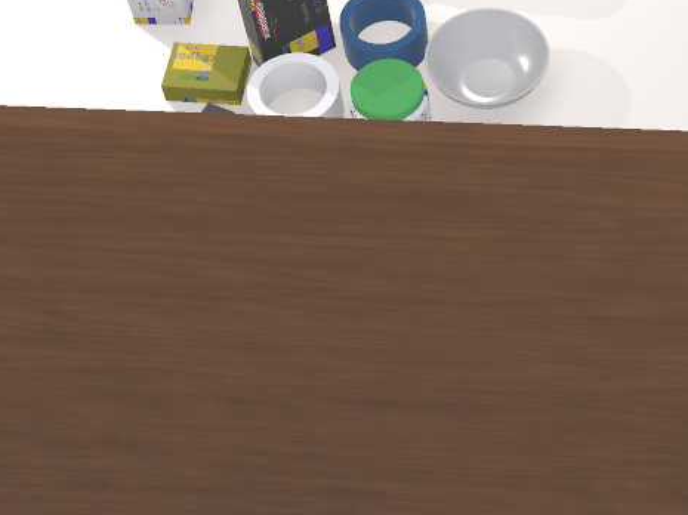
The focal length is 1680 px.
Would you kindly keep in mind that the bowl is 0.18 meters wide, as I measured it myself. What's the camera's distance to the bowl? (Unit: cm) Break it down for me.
True span = 18.0 cm (given)
Opposite edges: (425, 58), (548, 58)
Apparent span = 548 - 425 = 123 px
Distance = focal length * true span / apparent span = 1680 * 18.0 / 123 = 245.9 cm
